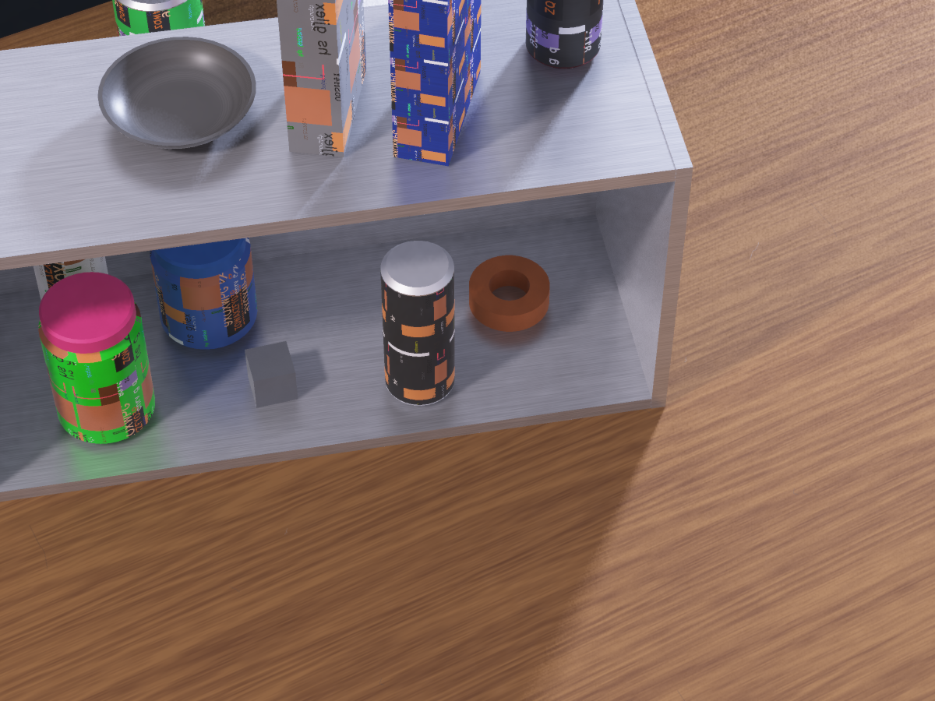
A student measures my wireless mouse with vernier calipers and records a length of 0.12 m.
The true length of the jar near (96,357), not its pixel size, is 0.13 m.
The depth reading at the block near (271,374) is 1.63 m.
